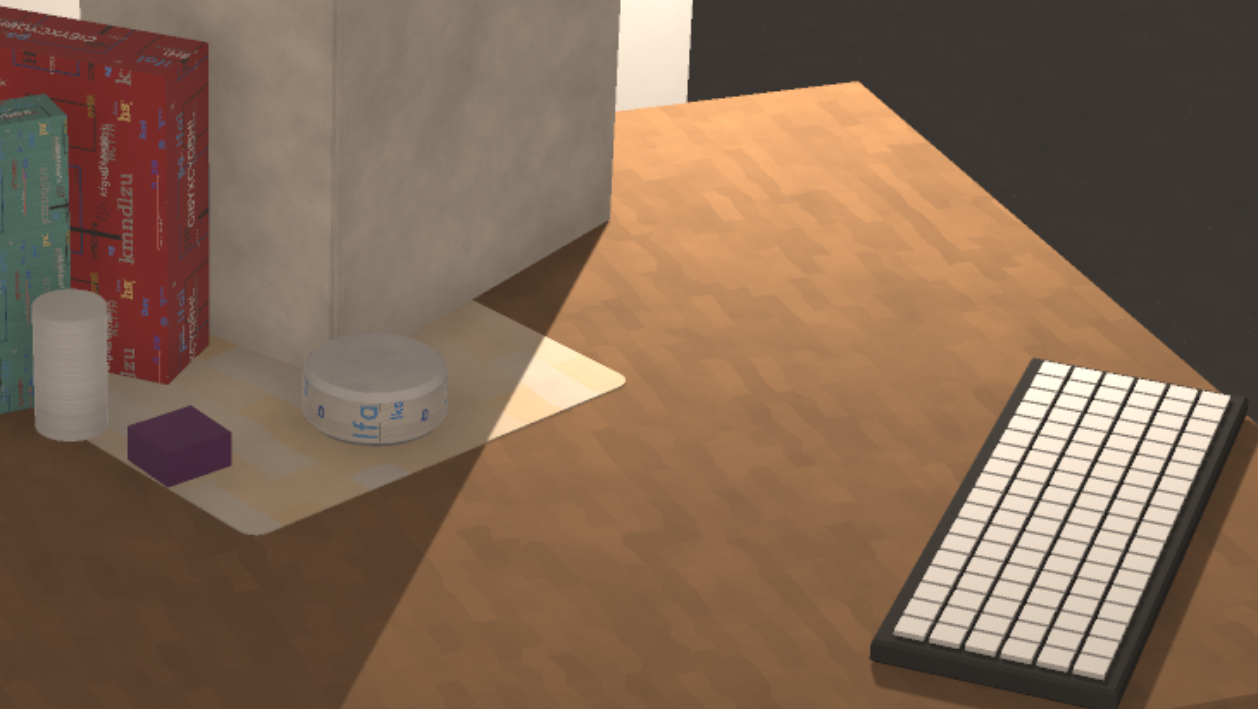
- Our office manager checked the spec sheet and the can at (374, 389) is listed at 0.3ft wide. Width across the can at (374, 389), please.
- 0.3ft
